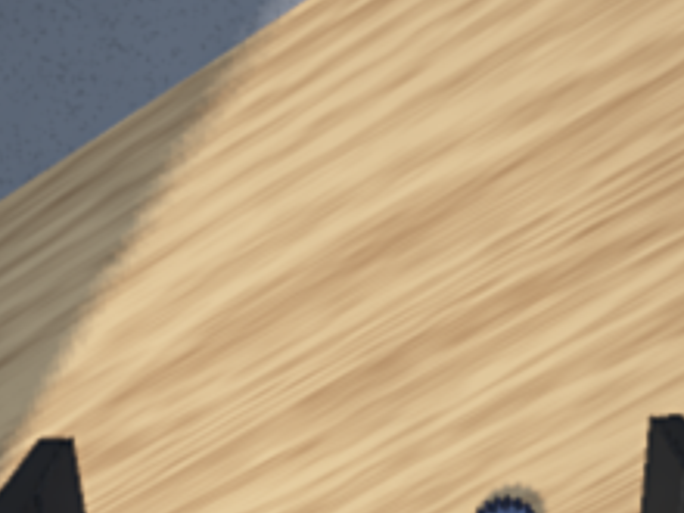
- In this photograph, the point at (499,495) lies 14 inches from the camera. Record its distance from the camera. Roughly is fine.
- 14 inches
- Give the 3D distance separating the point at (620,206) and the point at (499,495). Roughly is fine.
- Around 5 inches
